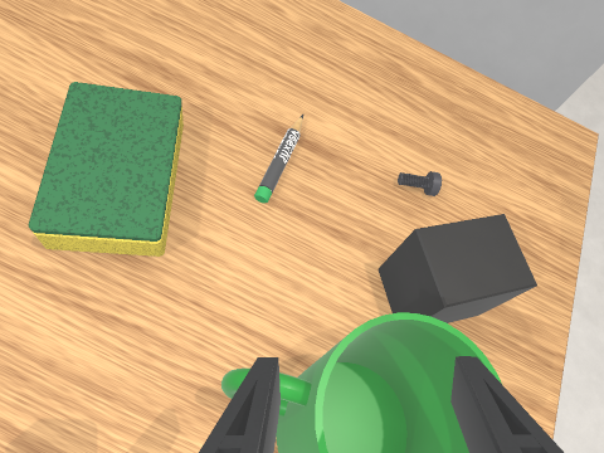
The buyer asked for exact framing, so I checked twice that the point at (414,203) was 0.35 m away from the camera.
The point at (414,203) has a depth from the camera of 0.35 m.
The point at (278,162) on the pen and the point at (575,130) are 0.29 m apart.
